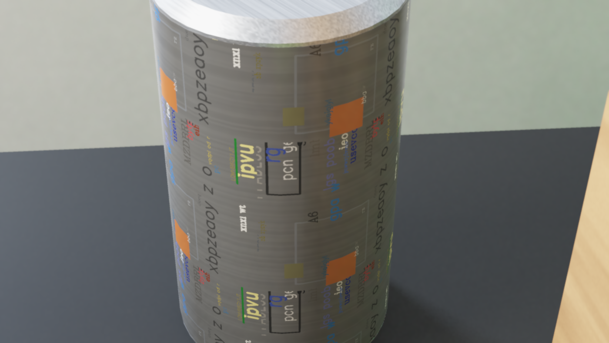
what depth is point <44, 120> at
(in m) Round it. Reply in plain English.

Around 0.66m.

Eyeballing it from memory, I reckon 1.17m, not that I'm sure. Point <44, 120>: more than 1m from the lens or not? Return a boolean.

false

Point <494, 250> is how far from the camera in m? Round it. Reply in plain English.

It's 0.35m away.

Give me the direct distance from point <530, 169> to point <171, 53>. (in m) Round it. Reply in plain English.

roughly 0.18m

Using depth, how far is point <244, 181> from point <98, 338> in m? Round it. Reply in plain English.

They're about 0.09m apart.

